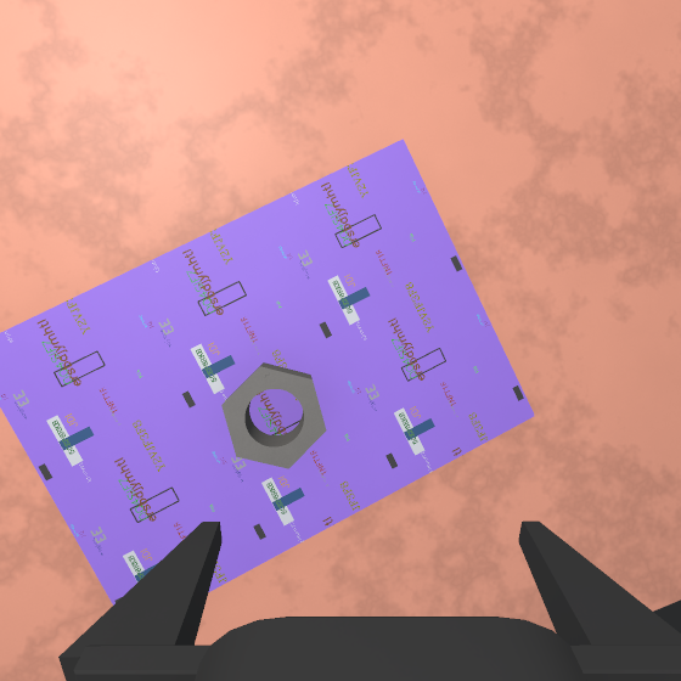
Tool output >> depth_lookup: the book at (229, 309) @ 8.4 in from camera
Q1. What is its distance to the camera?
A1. The z-distance from the camera to the book at (229, 309) is 8.4 in.

